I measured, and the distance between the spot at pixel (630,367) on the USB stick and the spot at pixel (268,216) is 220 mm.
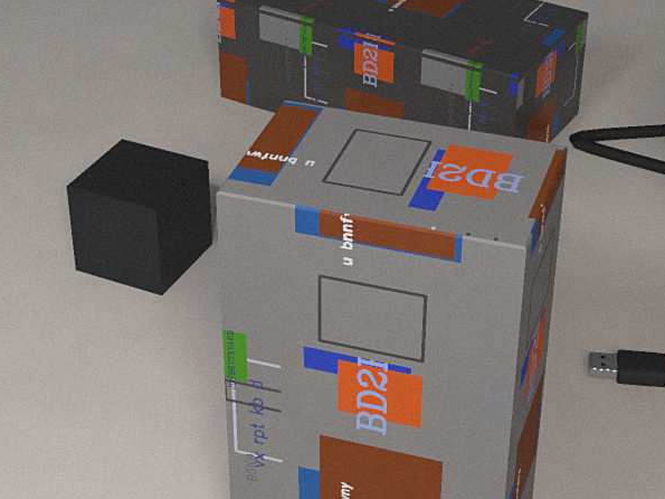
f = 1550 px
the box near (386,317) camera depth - 446 mm.
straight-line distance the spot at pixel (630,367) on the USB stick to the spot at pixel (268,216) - 220 mm.
